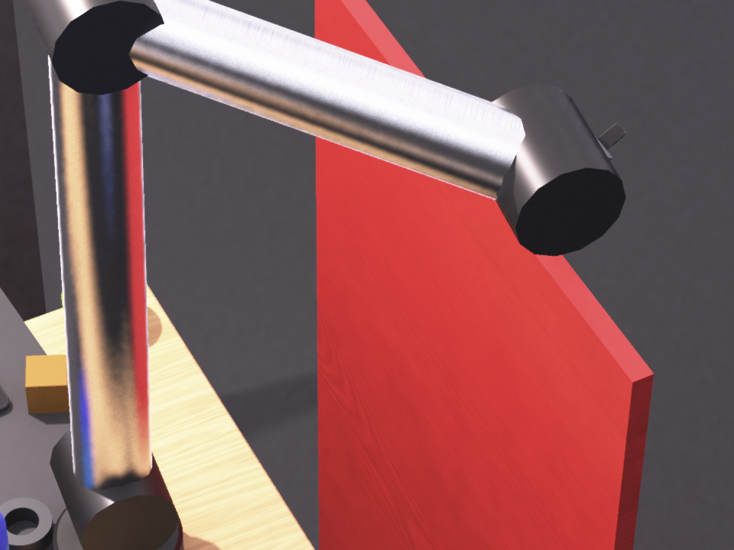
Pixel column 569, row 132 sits 2.16 metres from the camera.
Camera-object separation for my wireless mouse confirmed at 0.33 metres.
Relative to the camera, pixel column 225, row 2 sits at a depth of 4.12 metres.
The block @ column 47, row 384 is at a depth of 2.73 metres.
